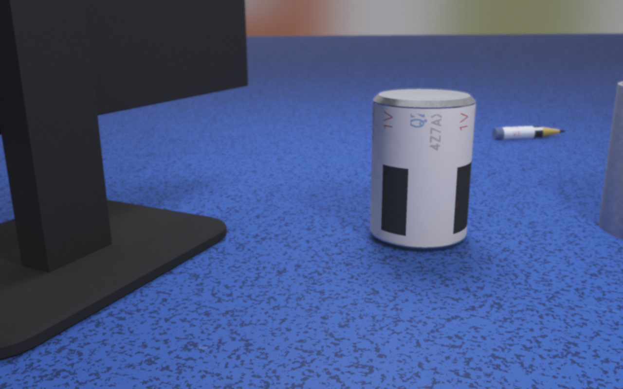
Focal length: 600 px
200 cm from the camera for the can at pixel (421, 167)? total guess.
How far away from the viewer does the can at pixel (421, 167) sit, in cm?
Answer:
41.8
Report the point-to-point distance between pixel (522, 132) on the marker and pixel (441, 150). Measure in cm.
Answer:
45.1
